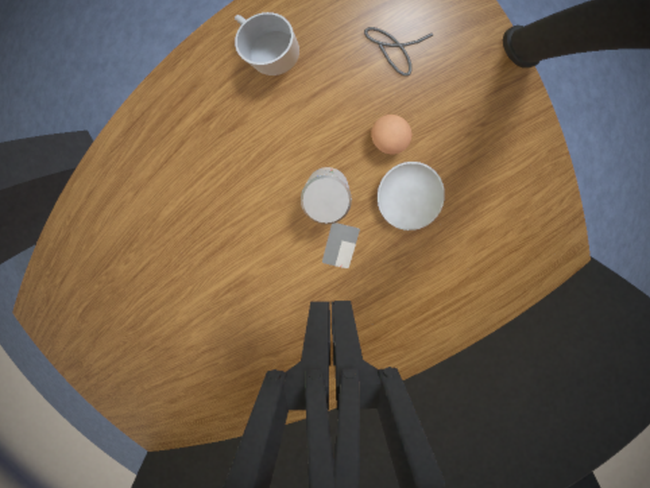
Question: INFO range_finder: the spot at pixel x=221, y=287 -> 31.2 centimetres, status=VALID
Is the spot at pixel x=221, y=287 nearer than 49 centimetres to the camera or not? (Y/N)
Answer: Y.

